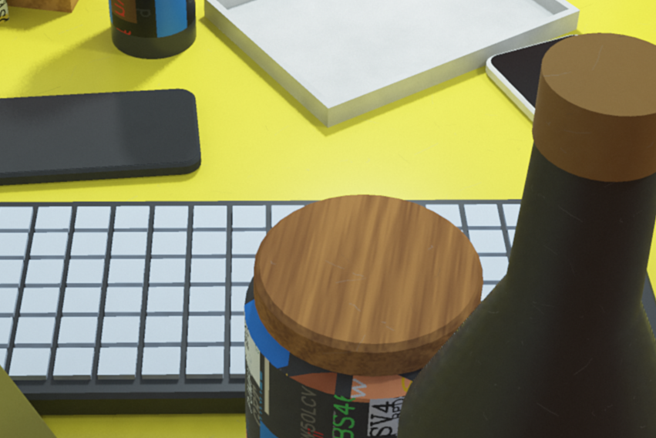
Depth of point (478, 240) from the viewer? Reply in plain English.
The depth of point (478, 240) is 681mm.
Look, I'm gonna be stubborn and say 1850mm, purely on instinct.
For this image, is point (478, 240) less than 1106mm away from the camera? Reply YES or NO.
YES
